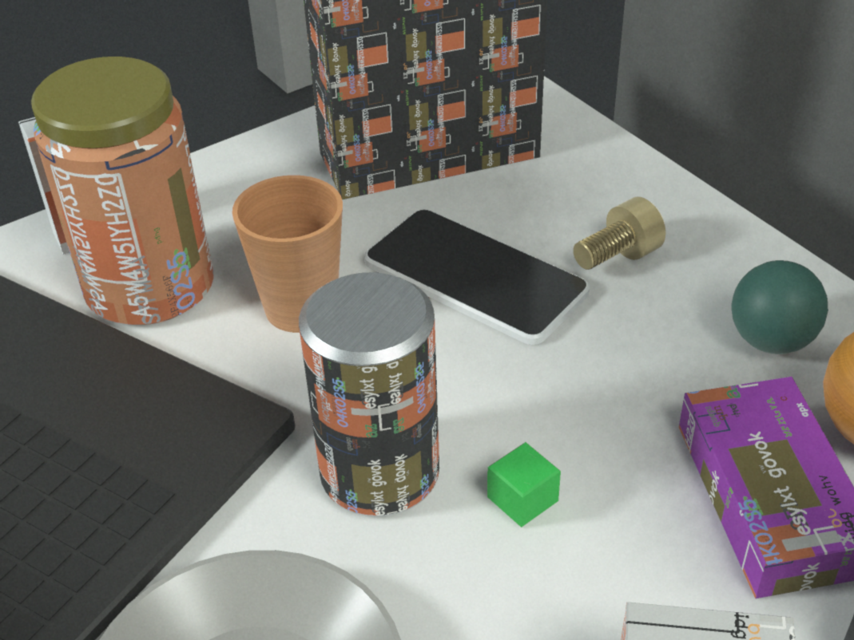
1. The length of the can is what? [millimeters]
The true length of the can, not its pixel size, is 132mm.
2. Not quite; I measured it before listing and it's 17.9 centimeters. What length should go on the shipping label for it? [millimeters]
The span of the can along its longest direction is 179mm.
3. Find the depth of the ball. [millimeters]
The distance between the lens and the ball is 944mm.
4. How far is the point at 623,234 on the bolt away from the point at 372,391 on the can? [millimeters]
As the crow flies, the point at 623,234 on the bolt to the point at 372,391 on the can is 366mm.
